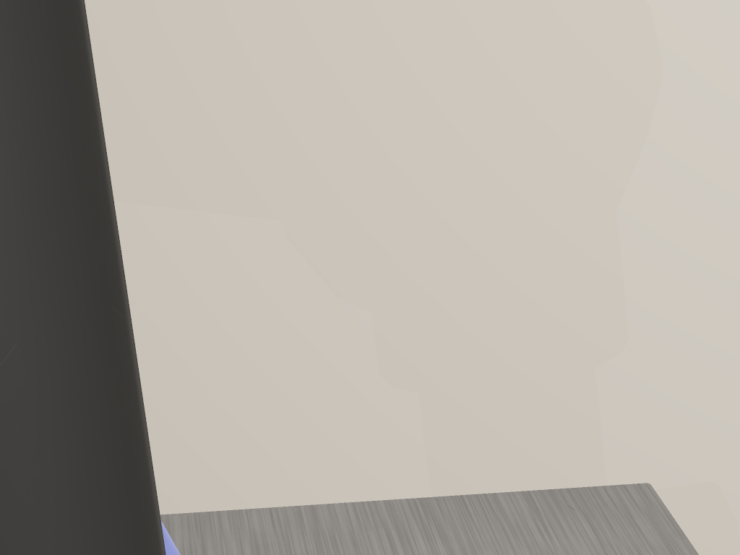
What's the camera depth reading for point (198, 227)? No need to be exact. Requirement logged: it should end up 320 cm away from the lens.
281 cm
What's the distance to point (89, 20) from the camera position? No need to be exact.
277 cm
